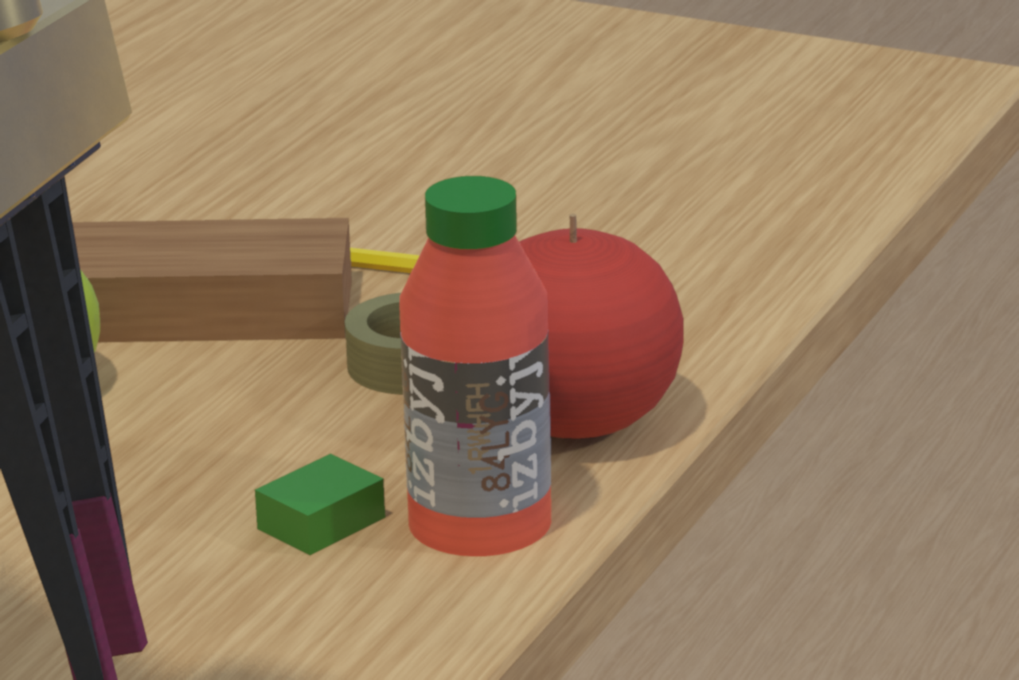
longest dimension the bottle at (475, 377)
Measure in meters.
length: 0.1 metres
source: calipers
0.1 metres end to end.
